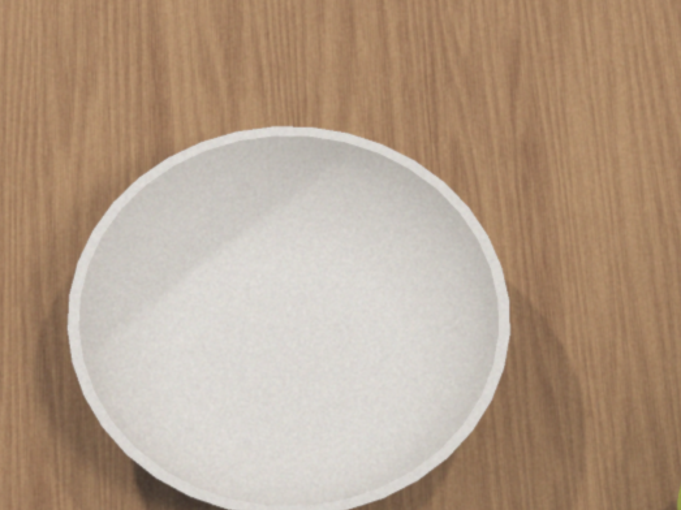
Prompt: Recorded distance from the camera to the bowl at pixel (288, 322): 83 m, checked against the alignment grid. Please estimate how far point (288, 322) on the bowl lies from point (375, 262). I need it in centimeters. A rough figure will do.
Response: My estimate is 3cm.

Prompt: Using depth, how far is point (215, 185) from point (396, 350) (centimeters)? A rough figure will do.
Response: I'd say 7cm.

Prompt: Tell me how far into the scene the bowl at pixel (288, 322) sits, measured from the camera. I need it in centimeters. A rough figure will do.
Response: 83 m can't be right. It looks like about 83cm.

